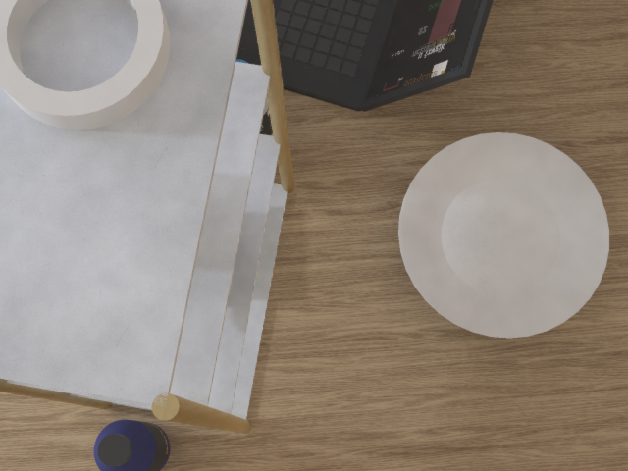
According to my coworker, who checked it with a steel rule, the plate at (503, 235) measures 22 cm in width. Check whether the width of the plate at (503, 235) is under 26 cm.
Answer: Yes.
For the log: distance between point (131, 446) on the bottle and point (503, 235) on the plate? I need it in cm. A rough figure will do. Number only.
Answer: 44
